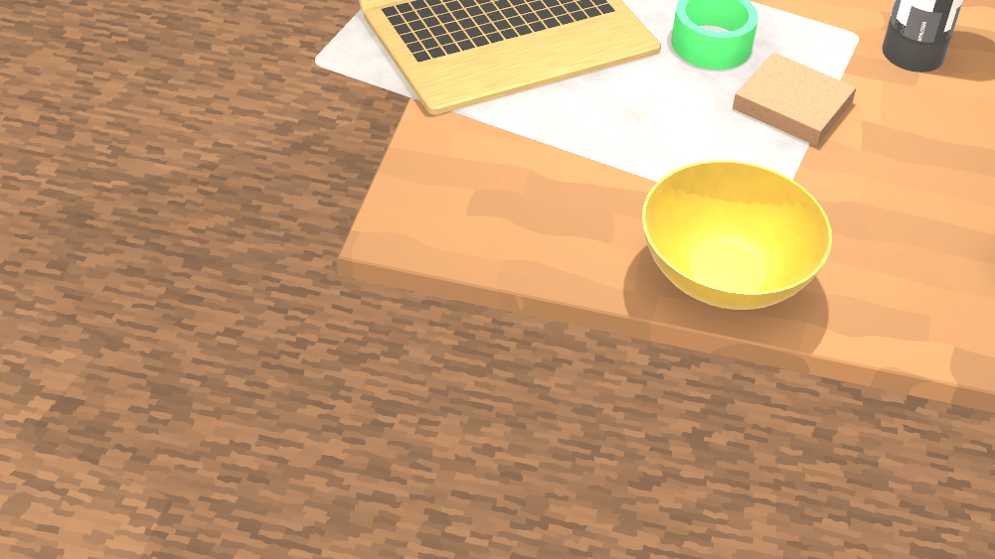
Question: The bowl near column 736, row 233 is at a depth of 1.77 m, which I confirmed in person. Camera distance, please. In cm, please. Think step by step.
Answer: Depth ≈ 177.0 cm (as stated)
No estimate is needed, so the answer is 177.0 cm.
